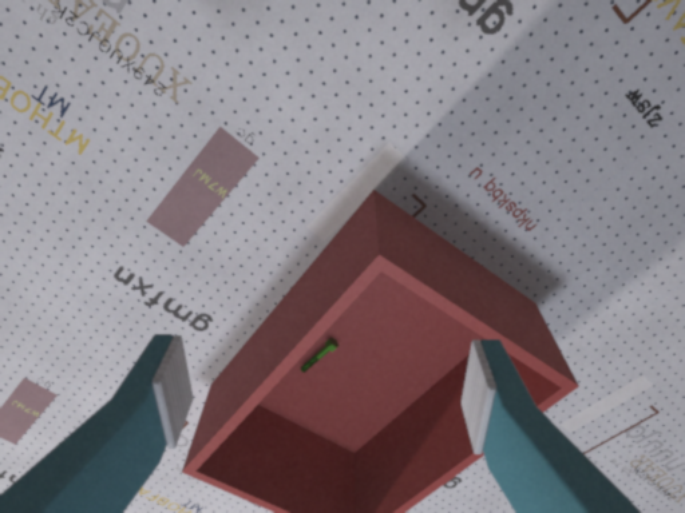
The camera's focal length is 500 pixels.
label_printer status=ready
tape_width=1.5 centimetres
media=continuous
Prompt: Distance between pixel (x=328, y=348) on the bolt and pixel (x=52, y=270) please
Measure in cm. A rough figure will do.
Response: 18

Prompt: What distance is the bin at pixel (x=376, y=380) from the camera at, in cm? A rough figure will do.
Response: 35

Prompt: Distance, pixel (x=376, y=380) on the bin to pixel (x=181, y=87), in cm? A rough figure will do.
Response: 22

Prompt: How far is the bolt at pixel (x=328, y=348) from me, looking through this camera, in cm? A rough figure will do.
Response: 33

